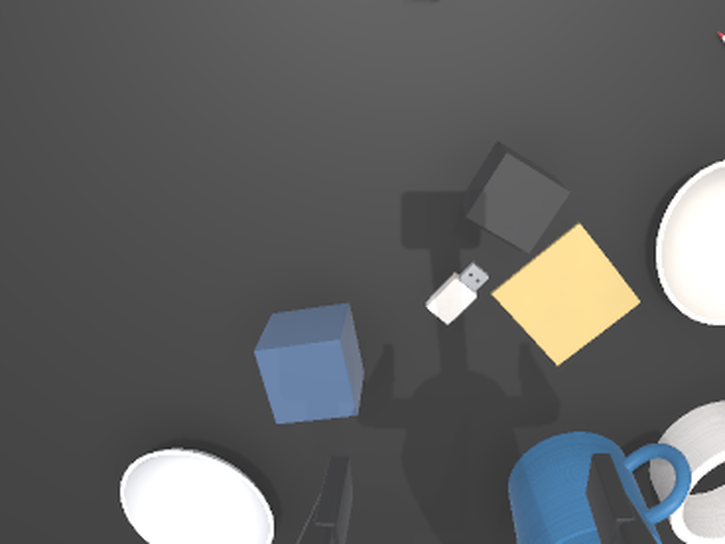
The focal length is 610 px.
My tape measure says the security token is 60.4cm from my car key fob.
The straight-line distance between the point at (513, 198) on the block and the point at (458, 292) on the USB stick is 7cm.
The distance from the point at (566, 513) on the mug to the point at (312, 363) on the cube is 16.4cm.
